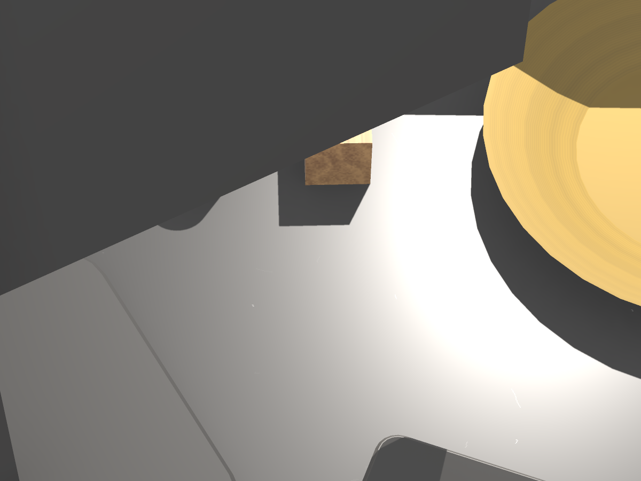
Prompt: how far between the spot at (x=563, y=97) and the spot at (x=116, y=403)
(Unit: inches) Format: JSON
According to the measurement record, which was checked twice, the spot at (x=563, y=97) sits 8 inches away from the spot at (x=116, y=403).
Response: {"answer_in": 8}

